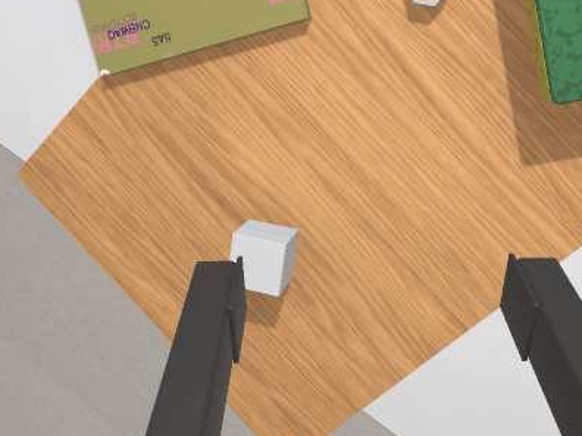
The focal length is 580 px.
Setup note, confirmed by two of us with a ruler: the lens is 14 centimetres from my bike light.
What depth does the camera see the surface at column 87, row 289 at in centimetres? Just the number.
139.5
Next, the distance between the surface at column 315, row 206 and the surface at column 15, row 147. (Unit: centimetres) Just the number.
21.2
